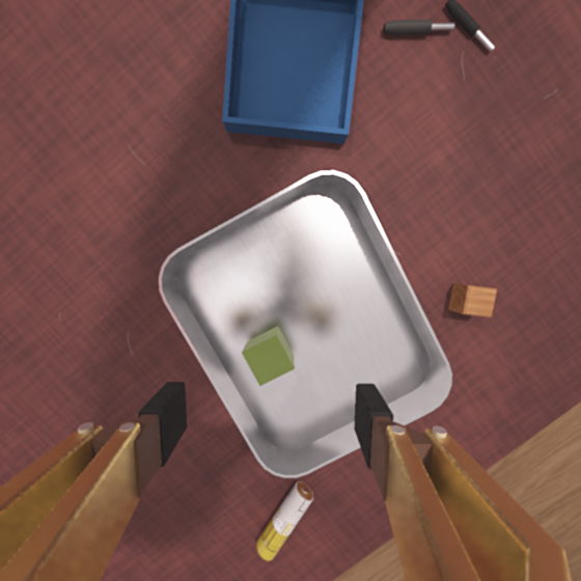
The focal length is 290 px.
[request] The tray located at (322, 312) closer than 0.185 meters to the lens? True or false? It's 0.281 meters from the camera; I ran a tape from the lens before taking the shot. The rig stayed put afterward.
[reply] false
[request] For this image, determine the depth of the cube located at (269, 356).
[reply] approximately 0.25 meters
